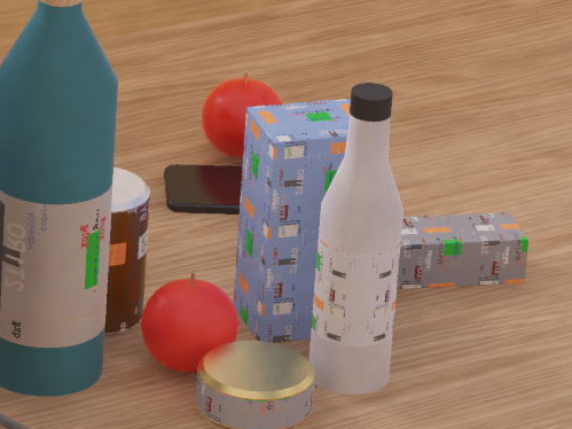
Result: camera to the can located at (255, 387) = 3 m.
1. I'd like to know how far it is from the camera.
3 m.
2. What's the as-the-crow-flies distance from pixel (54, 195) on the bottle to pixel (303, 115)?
0.23 m.
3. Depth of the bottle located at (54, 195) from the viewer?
2.97 m.
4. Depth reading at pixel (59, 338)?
3.02 m.
